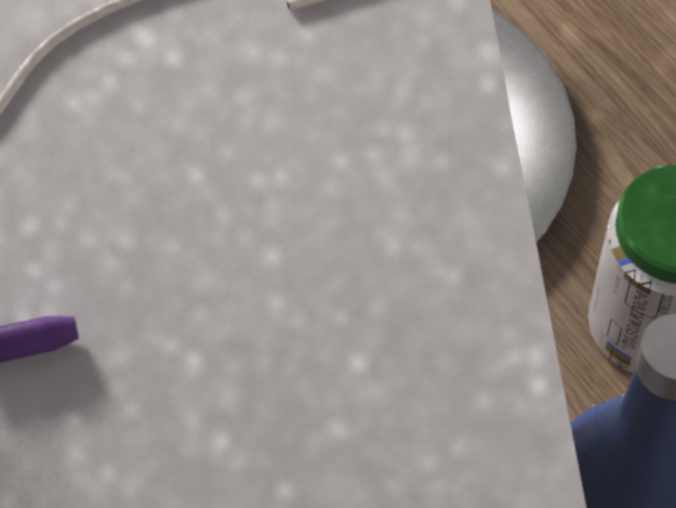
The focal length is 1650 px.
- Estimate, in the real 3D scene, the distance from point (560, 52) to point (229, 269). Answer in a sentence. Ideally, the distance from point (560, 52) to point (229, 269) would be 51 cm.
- Between point (560, 52) and point (229, 269), the distance is 70.9 cm.
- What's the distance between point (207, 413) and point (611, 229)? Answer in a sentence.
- The distance from point (207, 413) to point (611, 229) is 53.3 cm.
